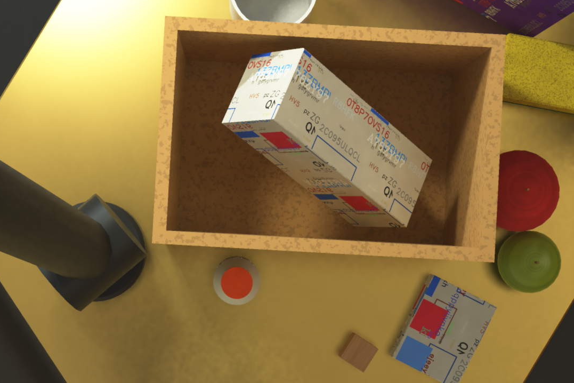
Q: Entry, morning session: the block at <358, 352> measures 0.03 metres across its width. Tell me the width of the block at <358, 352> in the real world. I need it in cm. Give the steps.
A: Physical size = 3.0 cm (given)
Answer: 3.0 cm
